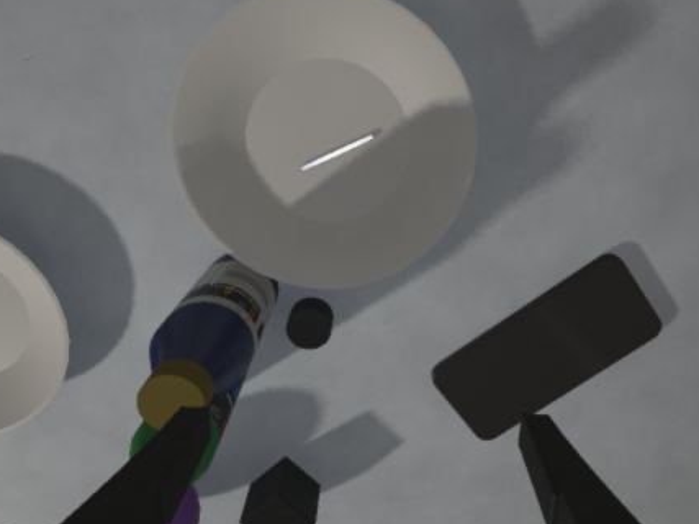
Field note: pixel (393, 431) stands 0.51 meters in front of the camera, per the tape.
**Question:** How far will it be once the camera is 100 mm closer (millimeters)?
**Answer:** 410 mm.

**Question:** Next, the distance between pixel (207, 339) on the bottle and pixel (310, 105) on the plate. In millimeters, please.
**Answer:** 193 mm.

